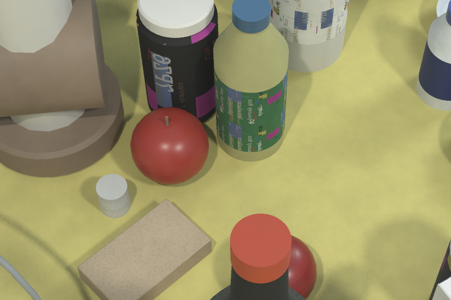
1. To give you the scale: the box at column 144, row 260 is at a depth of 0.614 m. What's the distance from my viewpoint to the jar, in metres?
0.618
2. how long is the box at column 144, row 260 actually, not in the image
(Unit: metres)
0.078
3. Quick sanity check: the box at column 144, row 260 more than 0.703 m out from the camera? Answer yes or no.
No.
